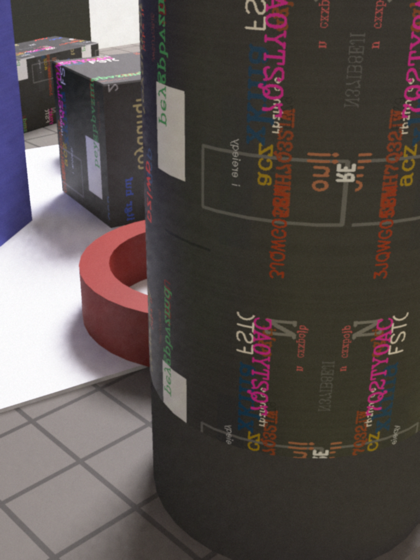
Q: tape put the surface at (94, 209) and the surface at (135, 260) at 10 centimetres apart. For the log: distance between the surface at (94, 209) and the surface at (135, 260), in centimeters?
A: 10 centimetres
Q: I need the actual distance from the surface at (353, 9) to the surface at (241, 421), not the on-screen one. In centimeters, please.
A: 11.9 centimetres
